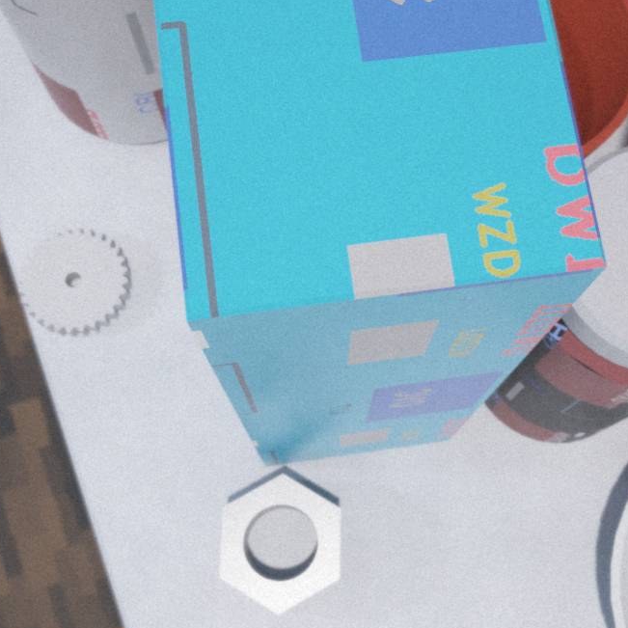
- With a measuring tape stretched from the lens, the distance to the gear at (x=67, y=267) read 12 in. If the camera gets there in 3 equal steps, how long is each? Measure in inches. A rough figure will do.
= 4
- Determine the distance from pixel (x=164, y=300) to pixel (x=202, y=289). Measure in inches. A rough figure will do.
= 7
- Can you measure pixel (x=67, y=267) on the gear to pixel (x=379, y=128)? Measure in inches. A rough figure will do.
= 8
